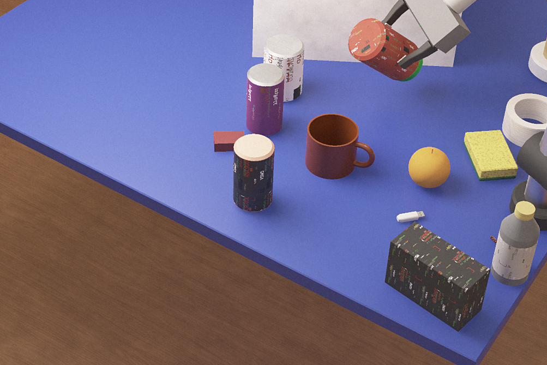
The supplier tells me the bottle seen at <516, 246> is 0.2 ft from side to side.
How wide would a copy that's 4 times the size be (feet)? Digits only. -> 0.8
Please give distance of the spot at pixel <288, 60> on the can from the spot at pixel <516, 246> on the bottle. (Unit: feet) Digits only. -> 1.9
